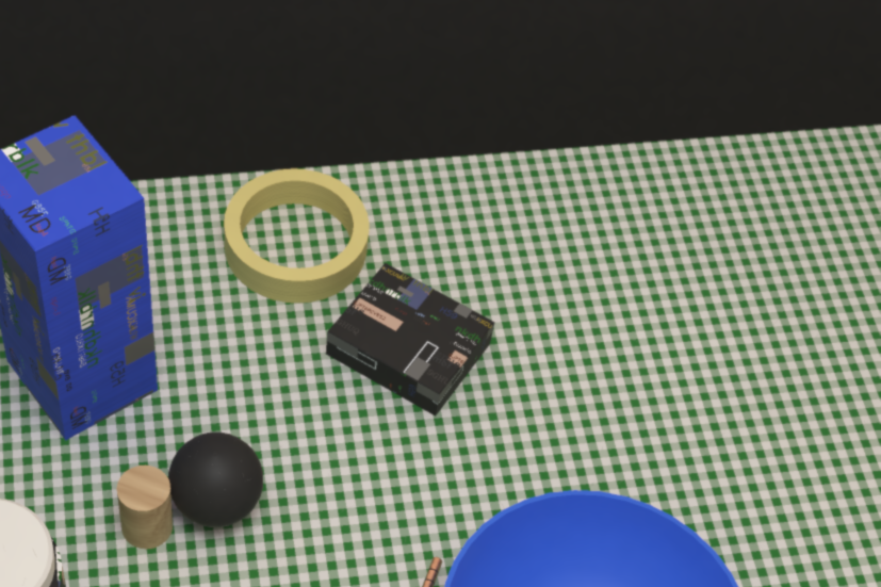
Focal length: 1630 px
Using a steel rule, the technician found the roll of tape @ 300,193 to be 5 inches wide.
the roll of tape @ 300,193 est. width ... 5 inches
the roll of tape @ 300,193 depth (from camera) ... 59 inches
